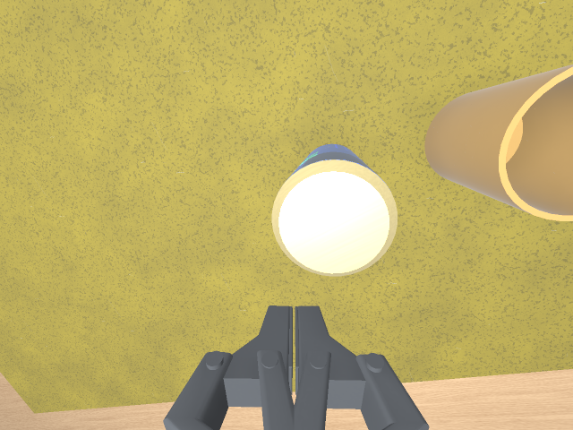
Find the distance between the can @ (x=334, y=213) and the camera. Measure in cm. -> 10 cm.
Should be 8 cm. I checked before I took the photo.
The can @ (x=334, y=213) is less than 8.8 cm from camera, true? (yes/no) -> Yes.
